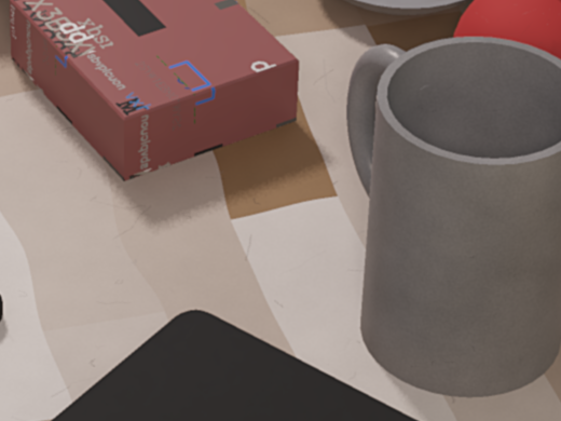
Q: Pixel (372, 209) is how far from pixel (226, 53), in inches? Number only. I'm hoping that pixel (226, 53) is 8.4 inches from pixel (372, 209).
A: 5.2
